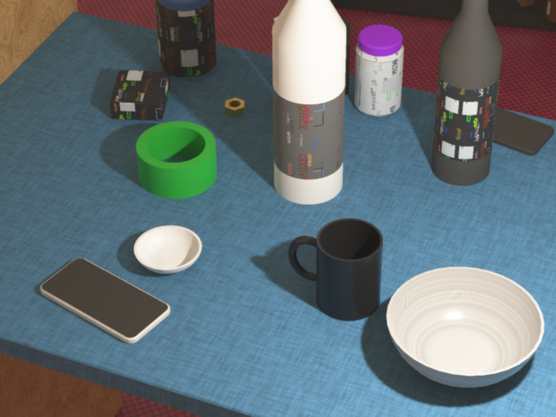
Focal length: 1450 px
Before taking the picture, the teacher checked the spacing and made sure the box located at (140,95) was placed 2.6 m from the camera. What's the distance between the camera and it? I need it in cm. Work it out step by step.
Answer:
Distance = 260.0 cm, as given
There's nothing to calculate: the depth is 260.0 cm.
